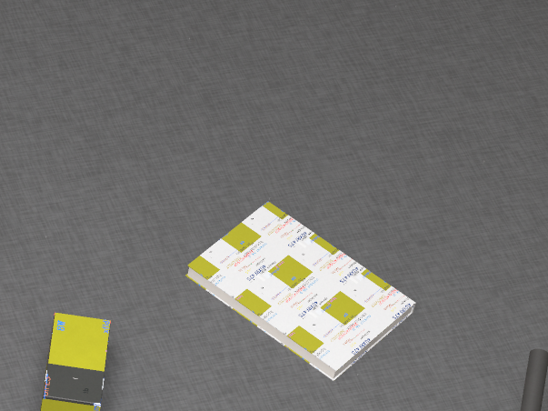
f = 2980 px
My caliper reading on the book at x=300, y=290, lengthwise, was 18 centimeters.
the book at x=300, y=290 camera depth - 276 centimeters
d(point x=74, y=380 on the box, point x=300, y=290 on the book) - 28 centimeters
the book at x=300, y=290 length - 18 centimeters
